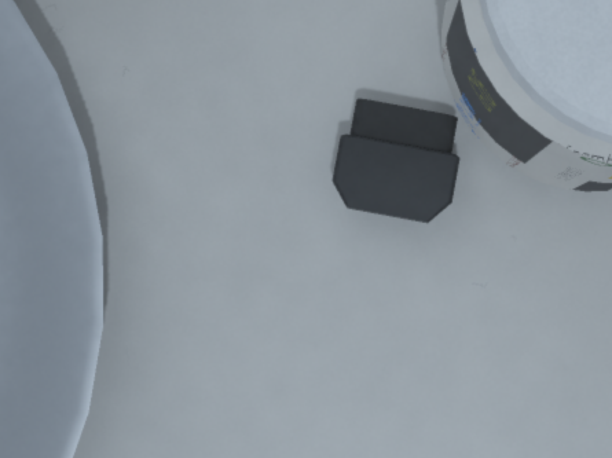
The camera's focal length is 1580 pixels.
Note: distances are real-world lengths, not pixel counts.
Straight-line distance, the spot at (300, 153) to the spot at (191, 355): 6cm.
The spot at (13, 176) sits 40.4cm from the camera.
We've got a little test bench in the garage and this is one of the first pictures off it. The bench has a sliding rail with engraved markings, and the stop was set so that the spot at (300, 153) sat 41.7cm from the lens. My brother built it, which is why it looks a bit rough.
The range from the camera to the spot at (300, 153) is 41.7cm.
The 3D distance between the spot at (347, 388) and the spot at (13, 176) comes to 10.2cm.
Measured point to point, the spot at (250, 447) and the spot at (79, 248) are 6.9cm apart.
